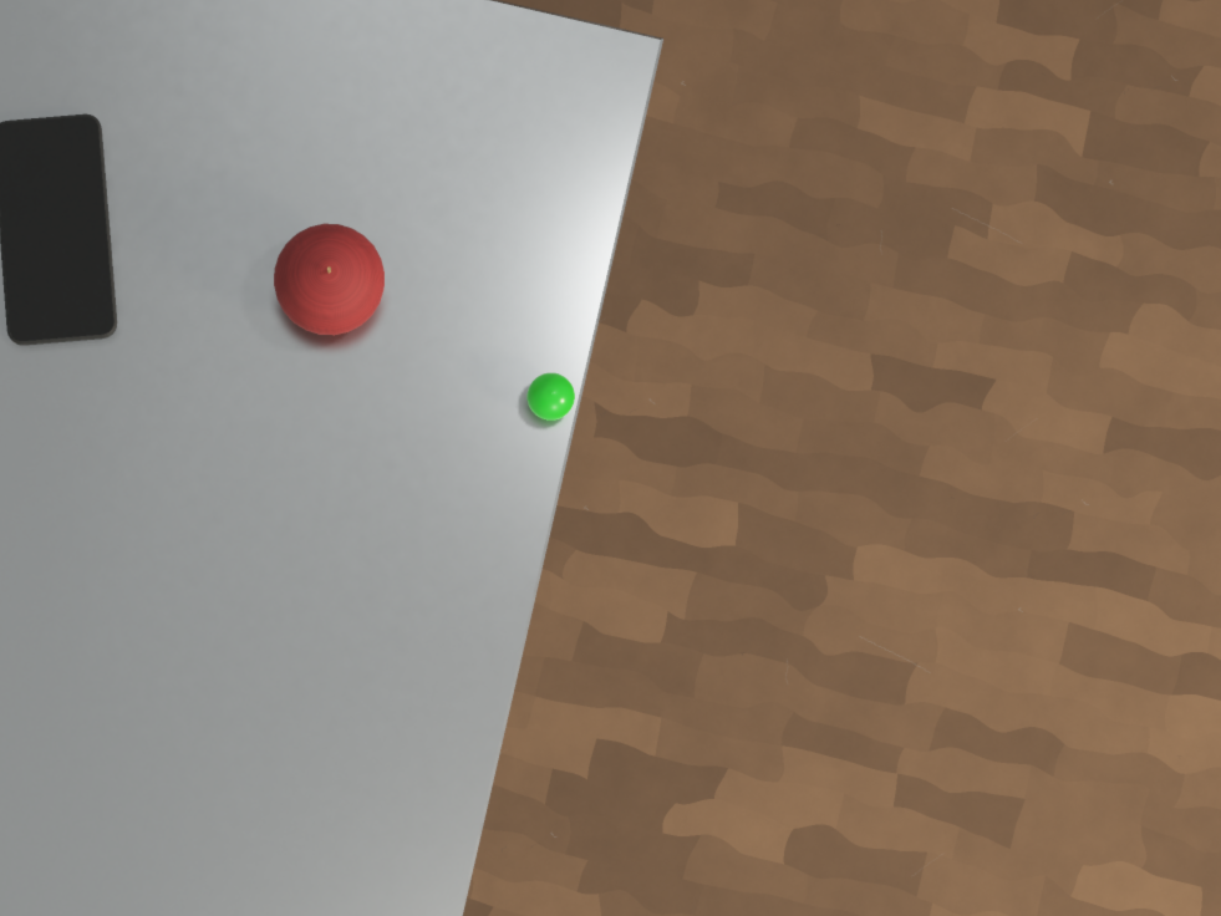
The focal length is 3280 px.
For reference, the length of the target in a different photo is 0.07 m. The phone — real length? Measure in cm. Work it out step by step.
Depth ≈ 215.7 cm
Edge pixels: (45, 117), (63, 341)
Size in pixels = √((63 − 45)² + (341 − 117)²) = 225 px
Real size = depth × size in pixels / focal length = 215.7 × 225 / 3280 = 14.8 cm
